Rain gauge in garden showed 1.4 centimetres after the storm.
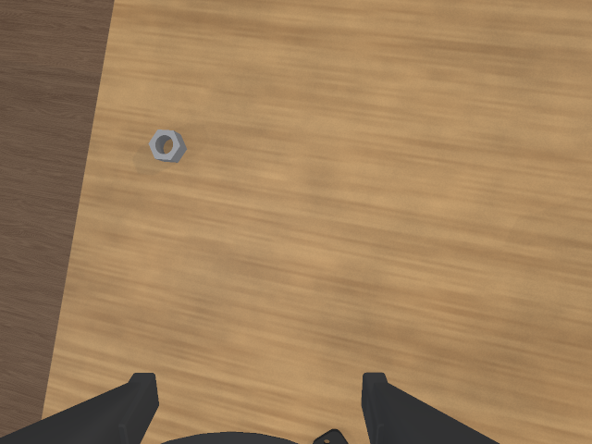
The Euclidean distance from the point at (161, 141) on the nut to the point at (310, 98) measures 10.3 centimetres.
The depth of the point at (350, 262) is 21.5 centimetres.
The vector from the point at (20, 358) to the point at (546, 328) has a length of 156.6 centimetres.
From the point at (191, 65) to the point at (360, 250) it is 16.7 centimetres.
